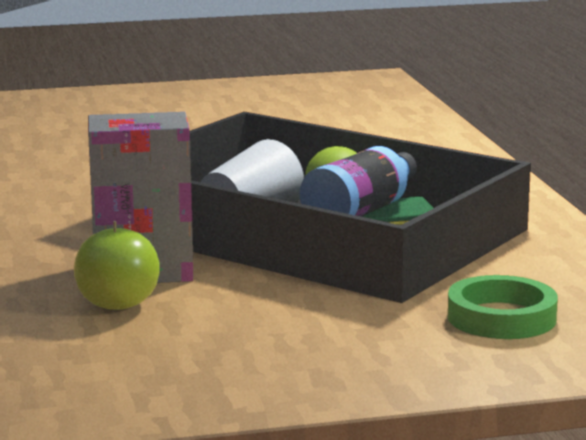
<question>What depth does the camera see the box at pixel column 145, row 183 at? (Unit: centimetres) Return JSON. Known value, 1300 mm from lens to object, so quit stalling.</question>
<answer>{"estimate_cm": 130}</answer>
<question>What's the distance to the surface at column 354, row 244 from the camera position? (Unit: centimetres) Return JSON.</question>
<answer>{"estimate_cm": 130}</answer>
